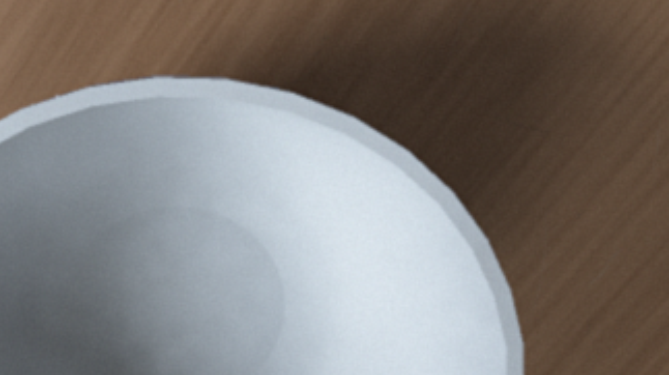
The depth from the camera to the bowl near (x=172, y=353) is 0.217 m.
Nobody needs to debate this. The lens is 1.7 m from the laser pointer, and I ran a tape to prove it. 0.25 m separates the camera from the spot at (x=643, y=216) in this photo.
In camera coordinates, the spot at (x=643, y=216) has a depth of 0.25 m.
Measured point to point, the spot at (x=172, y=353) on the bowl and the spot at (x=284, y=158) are 0.059 m apart.
